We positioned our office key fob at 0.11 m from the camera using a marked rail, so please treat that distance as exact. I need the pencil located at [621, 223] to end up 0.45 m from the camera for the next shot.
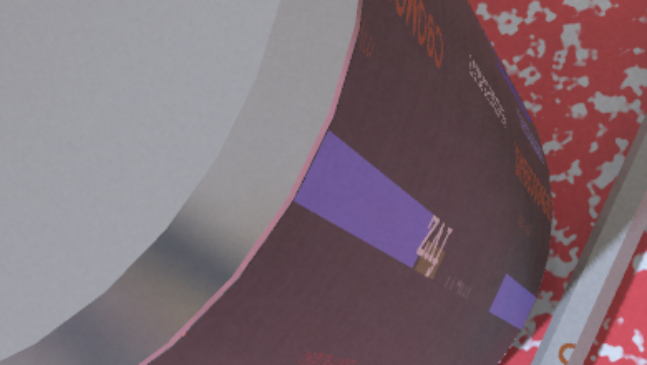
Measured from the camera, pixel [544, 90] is 0.18 m away.
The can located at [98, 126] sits 0.08 m from the camera.
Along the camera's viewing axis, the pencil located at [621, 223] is 0.17 m out.
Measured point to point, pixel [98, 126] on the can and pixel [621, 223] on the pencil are 0.11 m apart.
